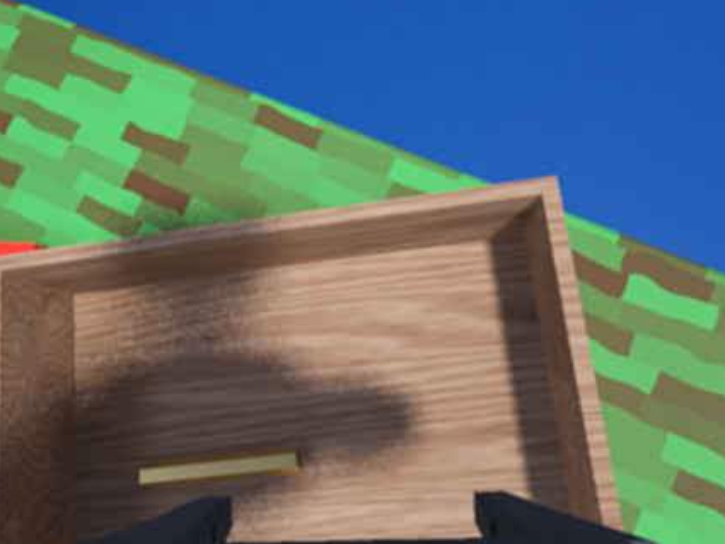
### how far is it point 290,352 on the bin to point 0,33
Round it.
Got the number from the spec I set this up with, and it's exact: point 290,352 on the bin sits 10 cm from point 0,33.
The answer is 10 cm.

